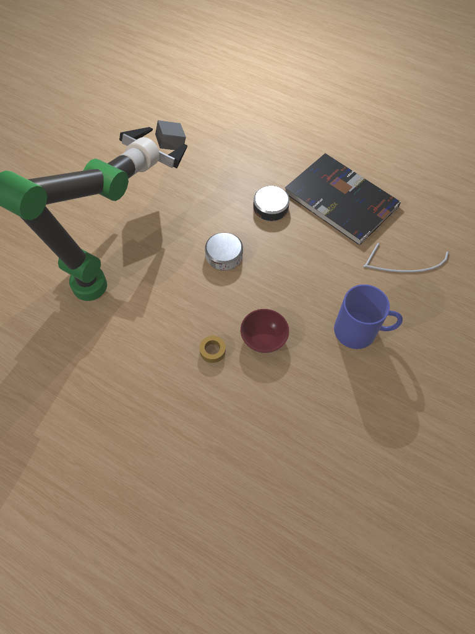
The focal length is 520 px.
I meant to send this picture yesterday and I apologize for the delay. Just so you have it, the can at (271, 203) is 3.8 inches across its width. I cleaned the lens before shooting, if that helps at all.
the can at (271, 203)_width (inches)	3.8
